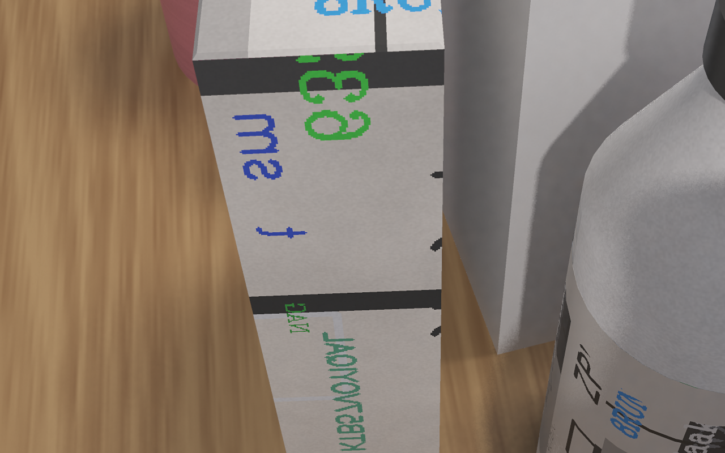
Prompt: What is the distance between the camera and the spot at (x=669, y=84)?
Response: 25.8 centimetres.

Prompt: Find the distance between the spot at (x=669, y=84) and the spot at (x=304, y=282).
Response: 9.9 centimetres.

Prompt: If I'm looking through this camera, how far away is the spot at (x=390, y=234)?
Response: 21.5 centimetres.

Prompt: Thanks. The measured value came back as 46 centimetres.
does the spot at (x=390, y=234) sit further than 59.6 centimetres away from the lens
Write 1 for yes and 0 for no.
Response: 0

